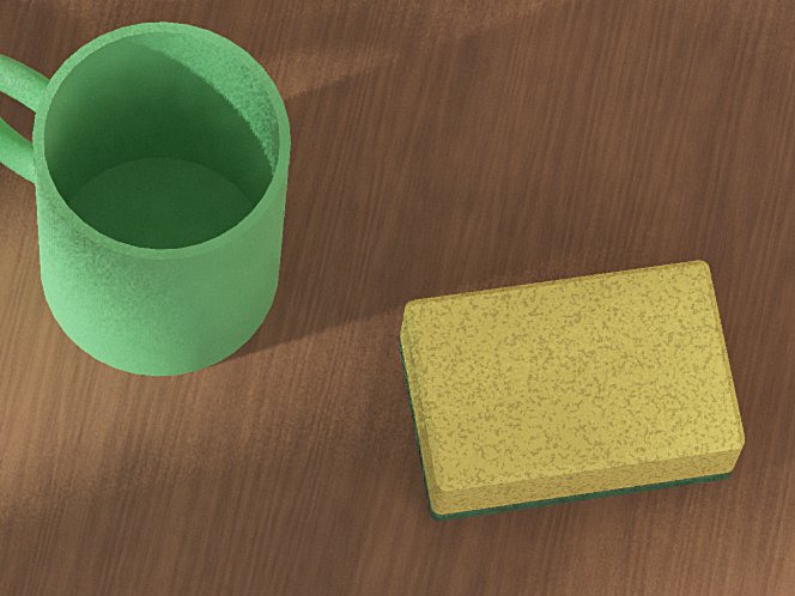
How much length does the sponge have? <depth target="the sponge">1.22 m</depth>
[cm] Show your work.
Depth = 122.0 cm (your figure)
Edge pixels: (412, 413), (729, 366)
Apparent span = sqrt((729 - 412)^2 + (413 - 366)^2) = 320 px
Focal length: about 4130 px
Real span = depth * apparent span / focal length = 122.0 * 320 / 4130 = 9.5 cm
